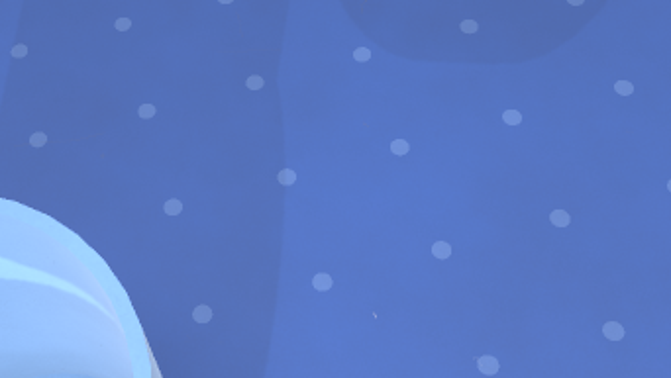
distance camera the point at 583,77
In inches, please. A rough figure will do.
13 inches
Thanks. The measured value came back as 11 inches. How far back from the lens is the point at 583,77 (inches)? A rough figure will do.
11 inches
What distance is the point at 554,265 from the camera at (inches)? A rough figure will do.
10 inches
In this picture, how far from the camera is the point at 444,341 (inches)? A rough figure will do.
10 inches
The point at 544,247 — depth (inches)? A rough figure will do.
10 inches
